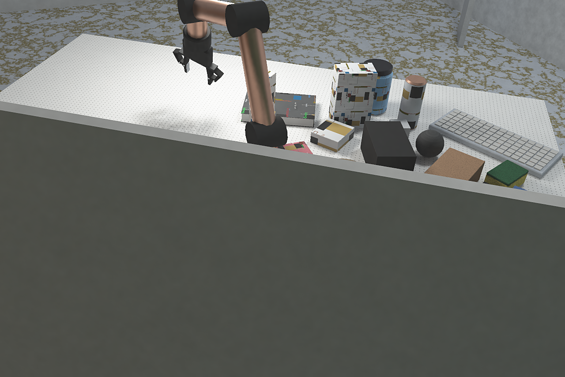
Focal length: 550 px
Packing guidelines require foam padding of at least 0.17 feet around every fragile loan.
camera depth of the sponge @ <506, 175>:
4 feet
